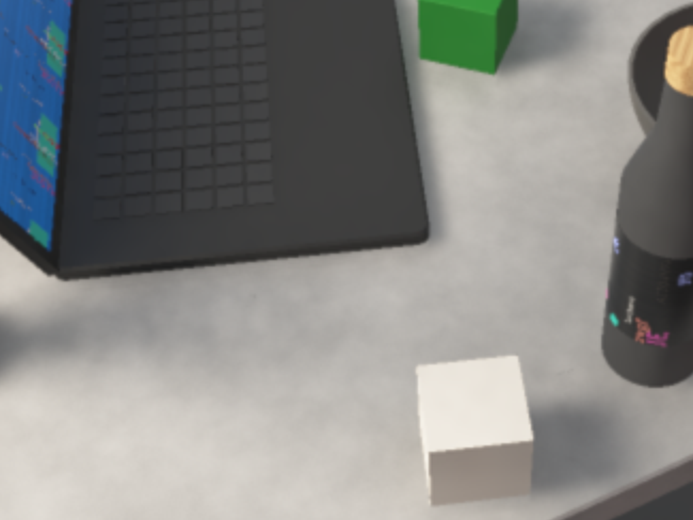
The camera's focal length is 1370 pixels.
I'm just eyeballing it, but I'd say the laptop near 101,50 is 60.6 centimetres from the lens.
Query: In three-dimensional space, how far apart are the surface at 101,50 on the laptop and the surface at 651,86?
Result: About 38.1 centimetres, straight-line.
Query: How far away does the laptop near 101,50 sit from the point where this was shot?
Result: 97.3 centimetres, roughly.
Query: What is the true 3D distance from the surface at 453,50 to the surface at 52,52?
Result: The distance is about 26.9 centimetres.
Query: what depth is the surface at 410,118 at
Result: I'd estimate 91 centimetres.
